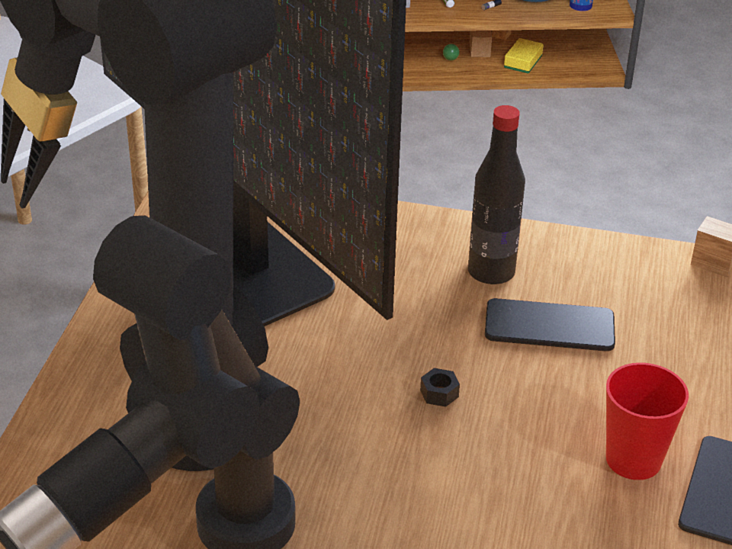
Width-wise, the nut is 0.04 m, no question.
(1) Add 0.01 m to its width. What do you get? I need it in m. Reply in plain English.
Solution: It works out to 0.05 m.
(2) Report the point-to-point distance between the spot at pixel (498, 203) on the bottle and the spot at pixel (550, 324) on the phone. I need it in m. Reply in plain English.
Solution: The 3D distance between the spot at pixel (498, 203) on the bottle and the spot at pixel (550, 324) on the phone comes to 0.15 m.
